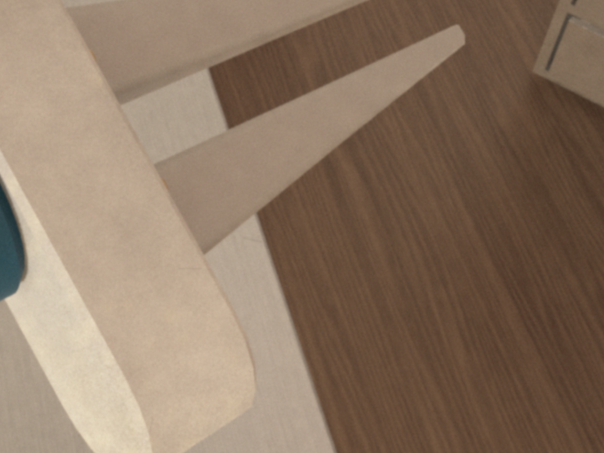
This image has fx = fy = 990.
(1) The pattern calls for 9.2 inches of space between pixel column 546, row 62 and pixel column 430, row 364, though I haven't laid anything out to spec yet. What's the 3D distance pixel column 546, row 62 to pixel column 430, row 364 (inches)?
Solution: roughly 22.3 inches
